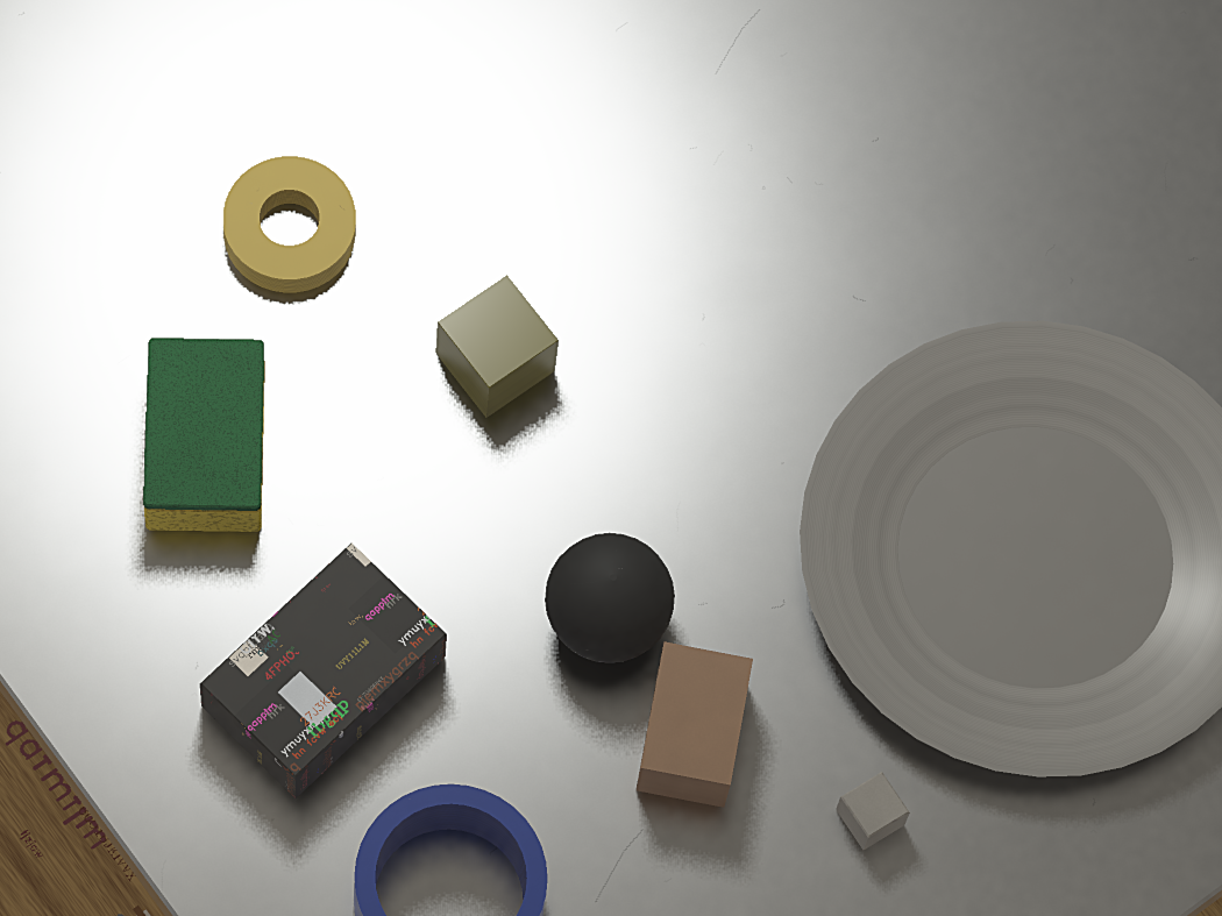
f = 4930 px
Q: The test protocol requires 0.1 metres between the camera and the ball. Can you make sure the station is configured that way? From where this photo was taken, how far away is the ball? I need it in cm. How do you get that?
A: True span ≈ 6.5 cm
Opposite edges: (557, 633), (662, 562)
Apparent span = sqrt((662 - 557)^2 + (633 - 562)^2) = 127 px
Distance = focal length * true span / apparent span = 4930 * 6.5 / 127 = 252.3 cm
